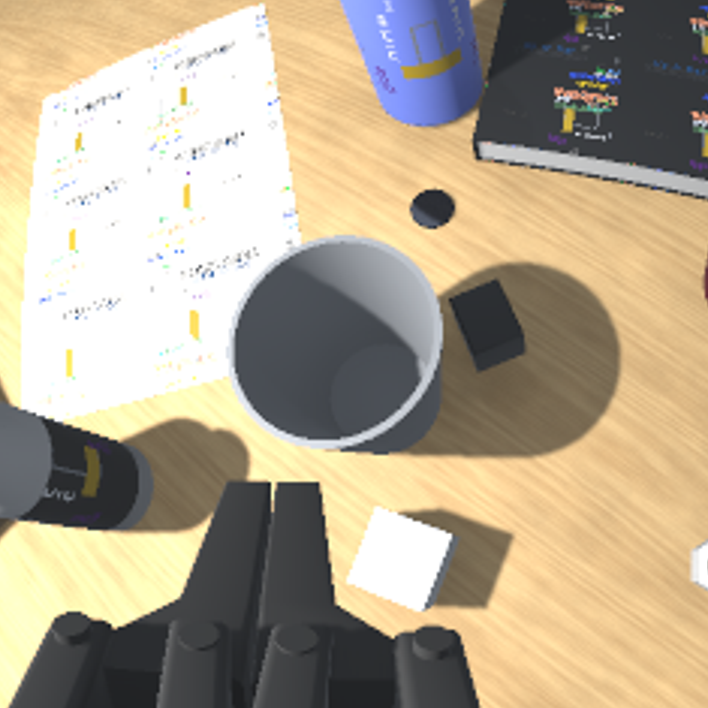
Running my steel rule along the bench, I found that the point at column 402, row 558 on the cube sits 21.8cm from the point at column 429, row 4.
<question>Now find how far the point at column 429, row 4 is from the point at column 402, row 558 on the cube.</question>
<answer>21.8cm.</answer>
